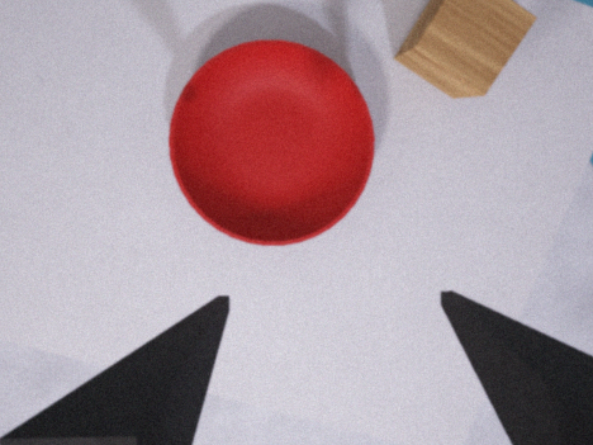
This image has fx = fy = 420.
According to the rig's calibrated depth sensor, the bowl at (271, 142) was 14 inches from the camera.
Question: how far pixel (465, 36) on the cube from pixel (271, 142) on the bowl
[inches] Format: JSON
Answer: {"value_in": 6.6}

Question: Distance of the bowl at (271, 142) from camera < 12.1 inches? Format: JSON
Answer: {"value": false}

